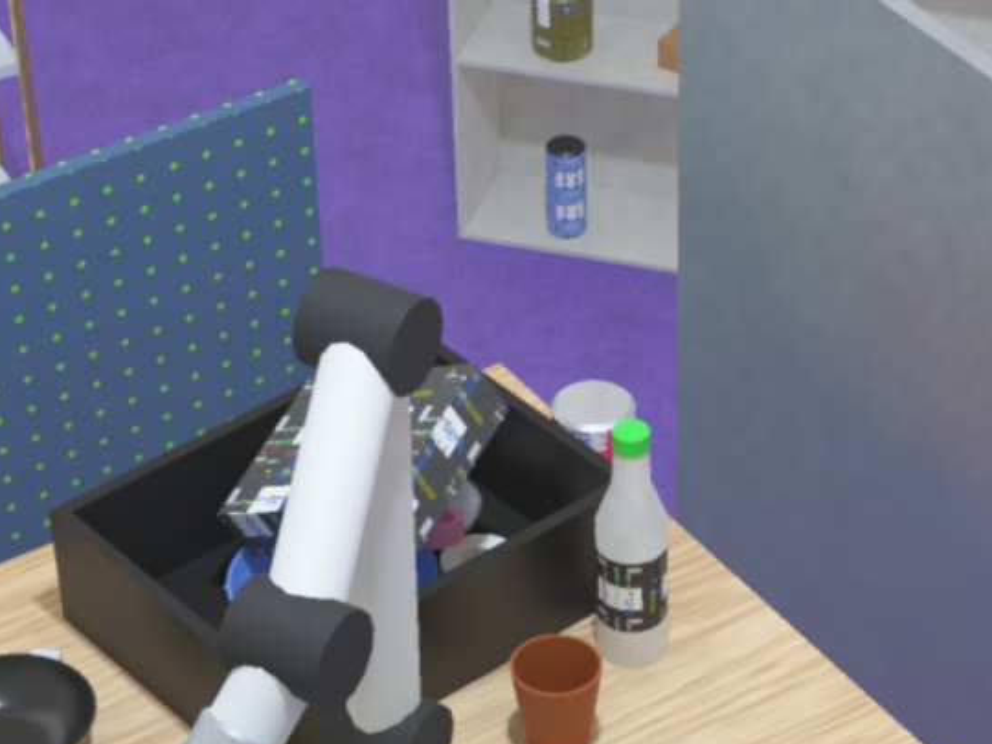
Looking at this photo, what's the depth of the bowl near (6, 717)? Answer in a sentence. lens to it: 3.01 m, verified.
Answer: Measured from the camera, the bowl near (6, 717) is 3.01 m away.
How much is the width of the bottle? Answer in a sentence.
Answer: The physical width of the bottle comes out to 0.06 m.
